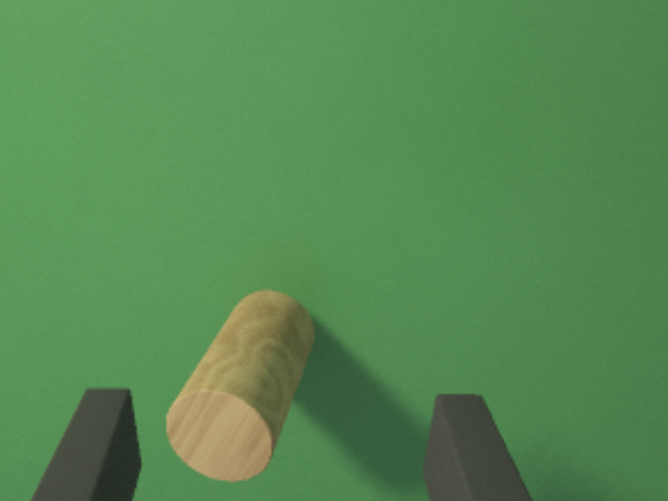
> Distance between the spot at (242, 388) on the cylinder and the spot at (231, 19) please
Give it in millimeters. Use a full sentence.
A string stretched from the spot at (242, 388) on the cylinder to the spot at (231, 19) would measure 124 millimetres.
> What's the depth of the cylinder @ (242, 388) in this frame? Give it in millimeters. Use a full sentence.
In camera coordinates, the cylinder @ (242, 388) has a depth of 185 millimetres.
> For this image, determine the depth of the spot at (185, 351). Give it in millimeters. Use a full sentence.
Seen from the camera, the spot at (185, 351) lies at a depth of 263 millimetres.
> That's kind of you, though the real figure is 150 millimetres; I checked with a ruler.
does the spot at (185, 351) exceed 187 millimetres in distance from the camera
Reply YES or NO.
NO
